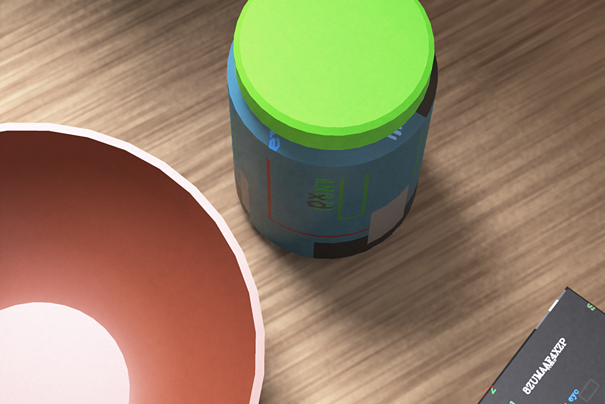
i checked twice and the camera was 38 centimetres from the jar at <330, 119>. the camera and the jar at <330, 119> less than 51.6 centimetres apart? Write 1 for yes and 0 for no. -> 1
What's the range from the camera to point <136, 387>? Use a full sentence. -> The depth of point <136, 387> is 43.9 centimetres.
